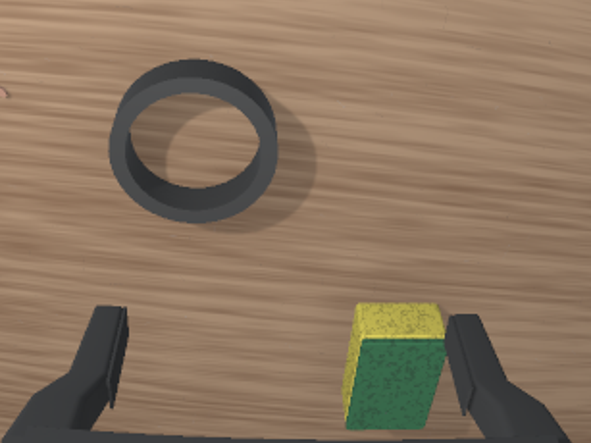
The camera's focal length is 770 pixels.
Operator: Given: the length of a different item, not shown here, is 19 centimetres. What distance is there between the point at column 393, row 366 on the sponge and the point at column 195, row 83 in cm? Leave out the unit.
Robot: 23.4
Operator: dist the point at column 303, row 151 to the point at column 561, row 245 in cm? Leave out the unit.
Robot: 19.4
